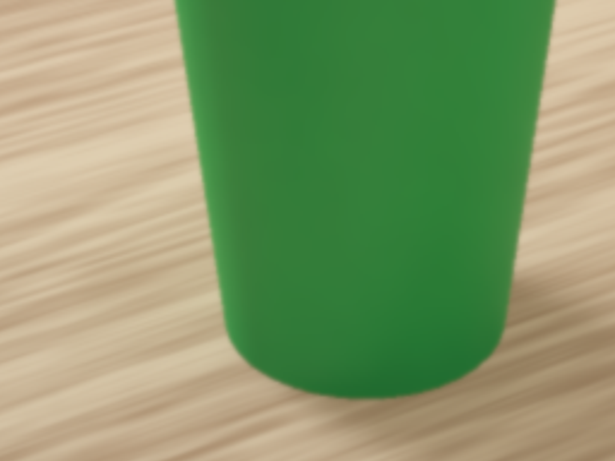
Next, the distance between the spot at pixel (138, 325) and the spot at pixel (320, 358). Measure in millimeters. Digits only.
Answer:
38
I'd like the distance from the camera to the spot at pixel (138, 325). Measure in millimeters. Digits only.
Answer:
331
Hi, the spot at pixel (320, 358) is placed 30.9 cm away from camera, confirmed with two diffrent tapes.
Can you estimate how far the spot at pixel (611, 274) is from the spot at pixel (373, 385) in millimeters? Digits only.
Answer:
55
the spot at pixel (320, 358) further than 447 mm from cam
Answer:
No.
